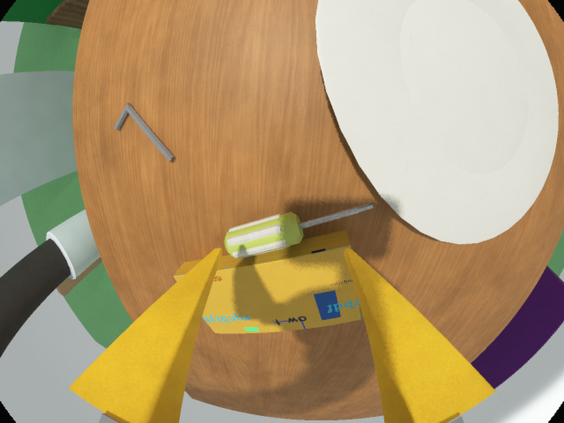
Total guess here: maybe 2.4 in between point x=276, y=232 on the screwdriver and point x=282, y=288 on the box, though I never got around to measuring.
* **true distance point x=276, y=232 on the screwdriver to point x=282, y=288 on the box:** 1.8 in
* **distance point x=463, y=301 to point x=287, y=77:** 11.1 in
